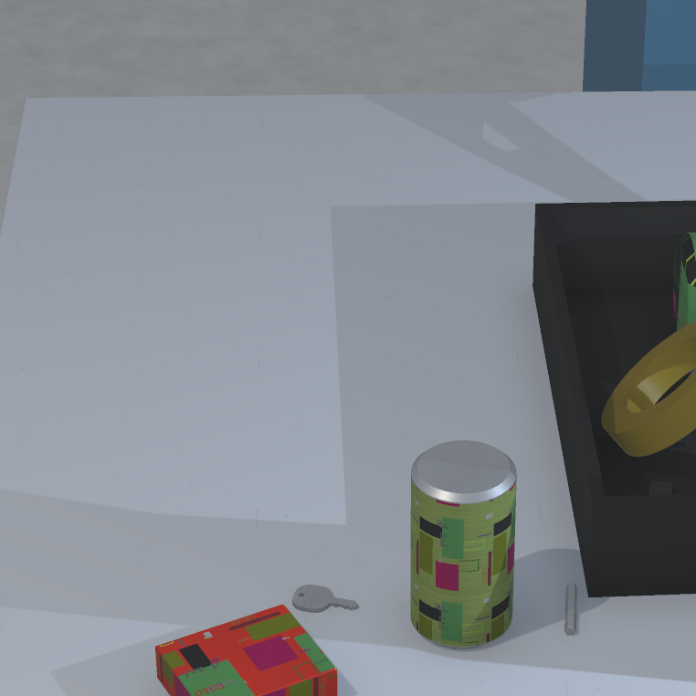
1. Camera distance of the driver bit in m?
1.63 metres.
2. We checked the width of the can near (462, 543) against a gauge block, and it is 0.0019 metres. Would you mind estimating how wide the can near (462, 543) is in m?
About 0.06 metres, going by the photo. Is 0.0019 metres a typo?
